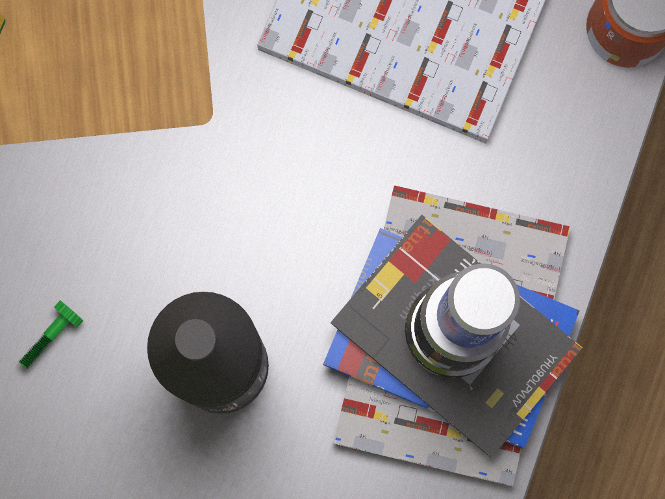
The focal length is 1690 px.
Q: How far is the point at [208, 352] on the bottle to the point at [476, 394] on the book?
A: 0.34 meters
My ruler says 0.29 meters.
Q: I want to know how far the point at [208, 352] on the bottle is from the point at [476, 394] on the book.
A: 0.29 meters
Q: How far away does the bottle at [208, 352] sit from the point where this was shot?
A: 1.06 meters
